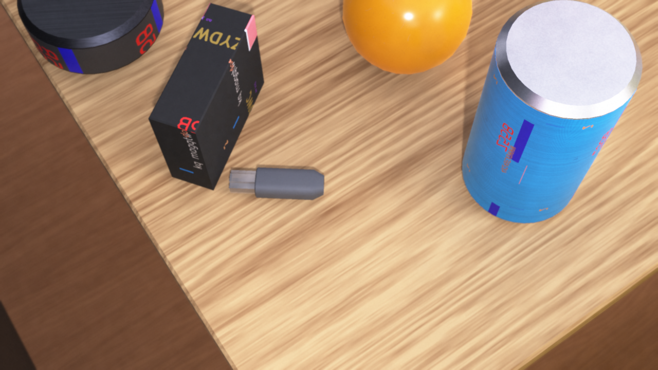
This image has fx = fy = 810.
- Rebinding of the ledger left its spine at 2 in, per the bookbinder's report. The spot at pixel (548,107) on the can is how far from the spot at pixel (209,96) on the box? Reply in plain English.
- The straight-line distance between the spot at pixel (209,96) on the box and the spot at pixel (548,107) on the can is 6.8 in.
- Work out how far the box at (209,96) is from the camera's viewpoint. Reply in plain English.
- The box at (209,96) sits 16.6 in from the camera.
